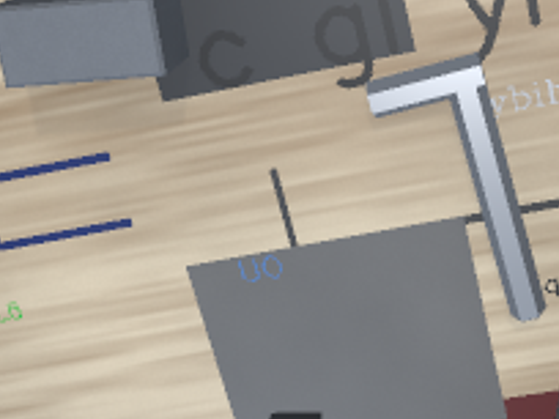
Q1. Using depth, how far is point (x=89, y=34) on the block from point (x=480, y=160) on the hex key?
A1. around 89 mm

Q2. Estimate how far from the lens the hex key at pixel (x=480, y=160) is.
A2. around 212 mm

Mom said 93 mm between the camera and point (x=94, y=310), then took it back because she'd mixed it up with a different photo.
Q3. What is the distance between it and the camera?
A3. around 254 mm

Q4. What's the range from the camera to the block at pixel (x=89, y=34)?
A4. around 204 mm

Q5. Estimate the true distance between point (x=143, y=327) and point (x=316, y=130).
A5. around 71 mm

